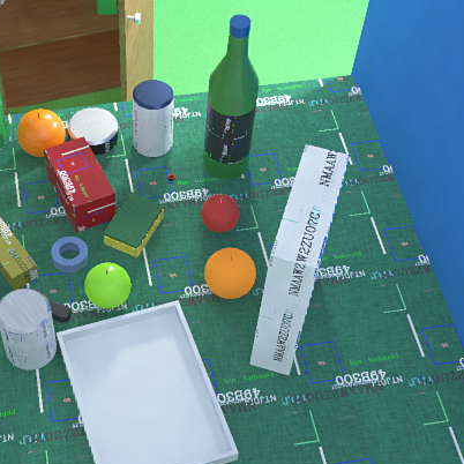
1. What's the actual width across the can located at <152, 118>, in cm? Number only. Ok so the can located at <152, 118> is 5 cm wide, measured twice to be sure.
5
